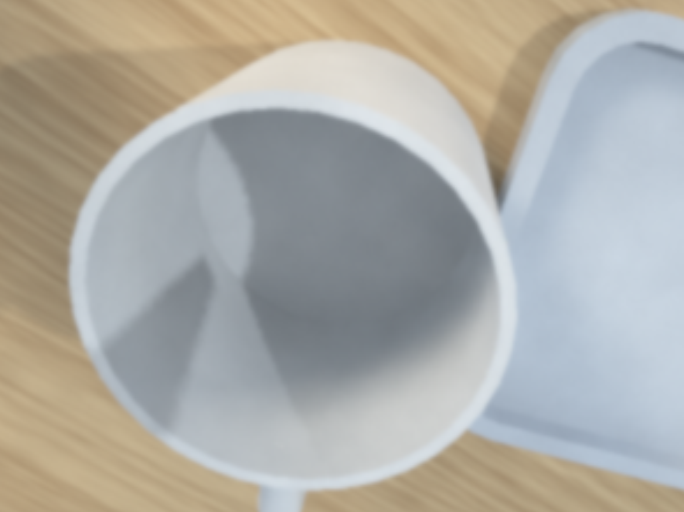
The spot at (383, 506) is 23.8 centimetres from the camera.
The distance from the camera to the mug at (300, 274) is 20.3 centimetres.
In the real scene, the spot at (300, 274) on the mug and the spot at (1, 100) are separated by 9.1 centimetres, point to point.
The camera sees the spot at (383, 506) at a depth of 23.8 centimetres.
